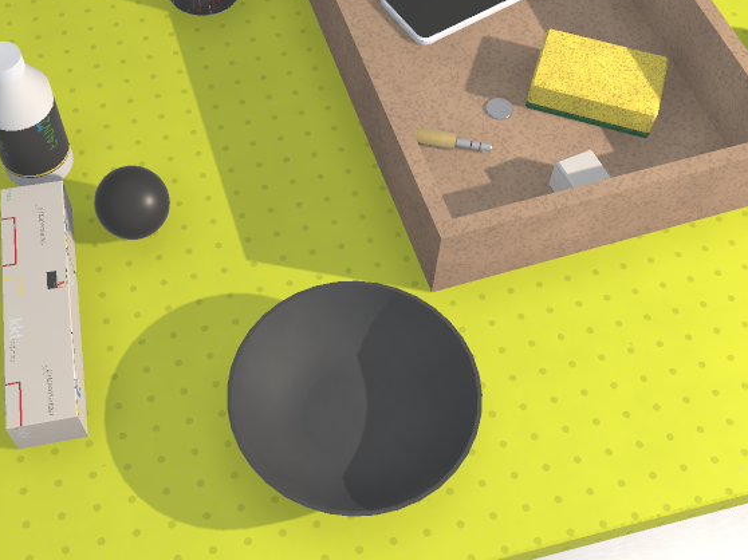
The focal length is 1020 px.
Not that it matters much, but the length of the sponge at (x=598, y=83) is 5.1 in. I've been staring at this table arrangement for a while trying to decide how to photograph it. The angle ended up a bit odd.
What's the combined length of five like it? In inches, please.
25.5 in
